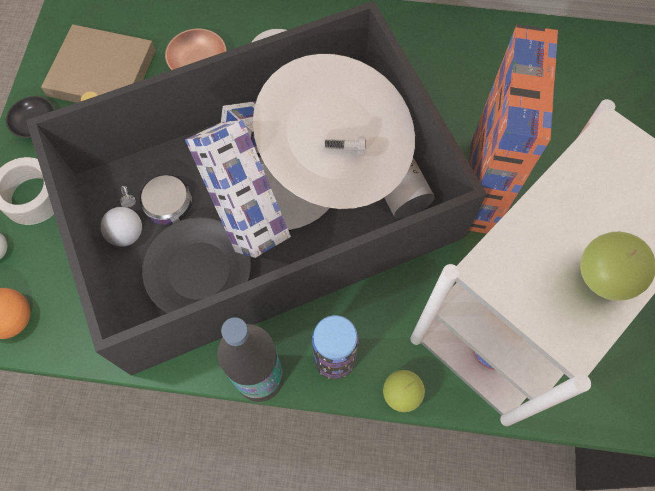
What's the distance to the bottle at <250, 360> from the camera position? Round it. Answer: Approx. 0.82 m
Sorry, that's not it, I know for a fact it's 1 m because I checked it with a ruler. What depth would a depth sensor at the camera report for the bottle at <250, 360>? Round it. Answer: 1 m
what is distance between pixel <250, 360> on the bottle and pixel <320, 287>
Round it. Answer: Approx. 0.3 m
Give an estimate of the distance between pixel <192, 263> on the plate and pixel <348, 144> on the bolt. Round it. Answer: Approx. 0.41 m
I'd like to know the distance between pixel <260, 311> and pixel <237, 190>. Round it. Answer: Approx. 0.24 m
